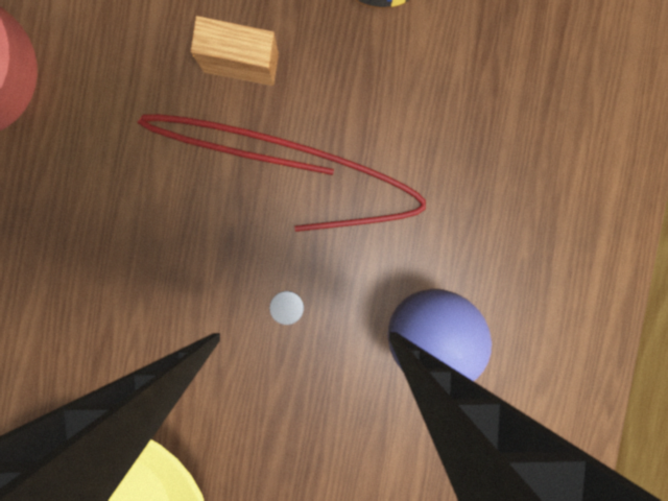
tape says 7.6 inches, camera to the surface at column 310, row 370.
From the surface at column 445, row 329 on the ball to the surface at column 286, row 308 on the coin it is 3.8 inches.
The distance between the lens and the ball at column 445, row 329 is 5.7 inches.
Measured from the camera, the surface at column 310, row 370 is 7.6 inches away.
